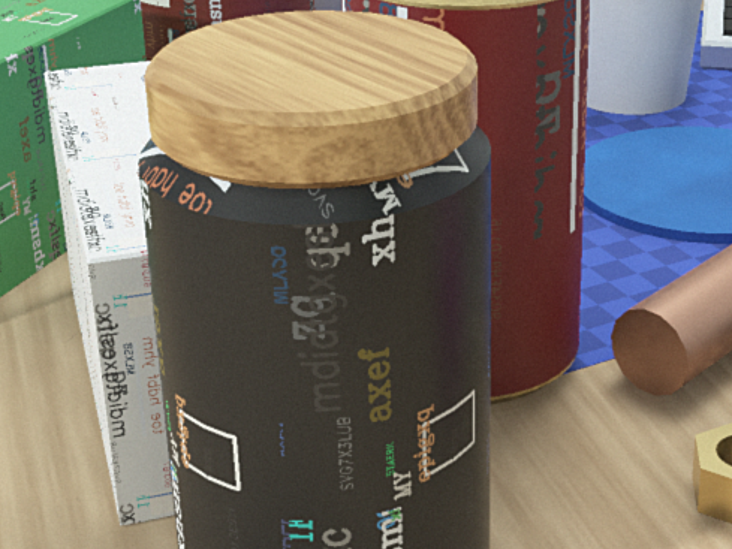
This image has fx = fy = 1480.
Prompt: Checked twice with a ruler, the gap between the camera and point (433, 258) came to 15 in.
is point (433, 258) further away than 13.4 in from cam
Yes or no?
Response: Yes.

